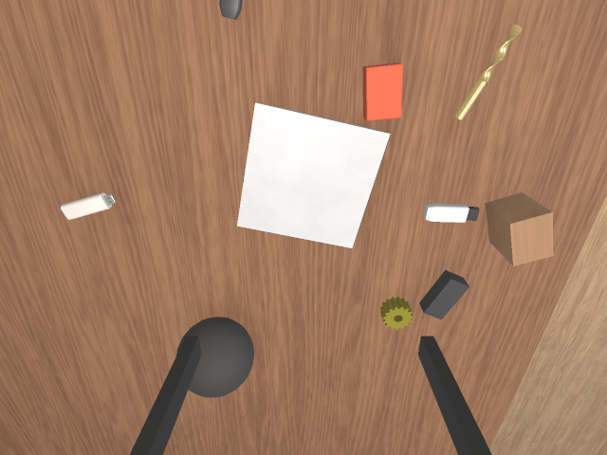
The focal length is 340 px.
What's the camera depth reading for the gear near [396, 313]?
13 inches.

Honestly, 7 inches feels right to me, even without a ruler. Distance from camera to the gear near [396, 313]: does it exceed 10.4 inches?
Yes.

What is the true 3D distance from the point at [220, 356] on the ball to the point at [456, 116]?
10.8 inches.

